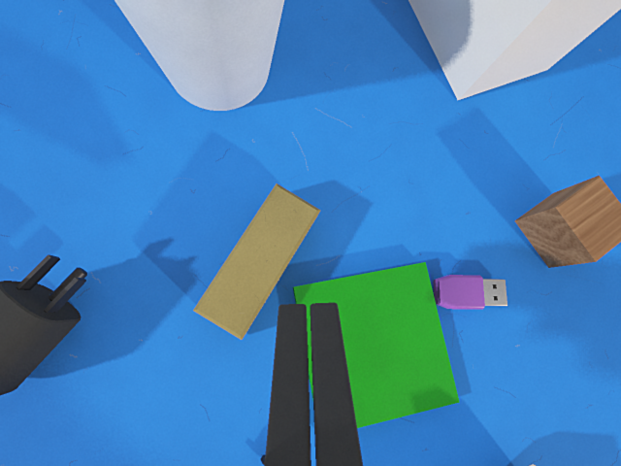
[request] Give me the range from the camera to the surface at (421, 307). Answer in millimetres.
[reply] 162 millimetres
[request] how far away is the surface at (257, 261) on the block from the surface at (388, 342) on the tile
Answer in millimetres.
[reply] 66 millimetres
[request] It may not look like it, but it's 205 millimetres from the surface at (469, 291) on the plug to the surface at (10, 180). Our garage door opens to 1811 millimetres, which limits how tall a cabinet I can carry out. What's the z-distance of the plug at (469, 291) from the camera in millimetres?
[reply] 163 millimetres
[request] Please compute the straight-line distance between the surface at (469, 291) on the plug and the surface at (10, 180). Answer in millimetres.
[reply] 205 millimetres
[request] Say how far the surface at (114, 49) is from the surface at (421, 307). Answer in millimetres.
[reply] 186 millimetres
